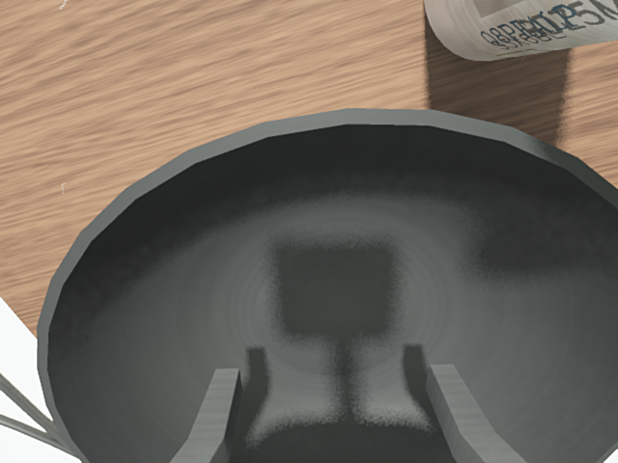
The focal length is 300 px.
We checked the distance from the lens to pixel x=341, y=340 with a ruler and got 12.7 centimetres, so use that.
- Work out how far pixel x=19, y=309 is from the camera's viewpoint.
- 12.3 centimetres
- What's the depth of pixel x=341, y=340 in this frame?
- 12.7 centimetres
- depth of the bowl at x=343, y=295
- 11.8 centimetres
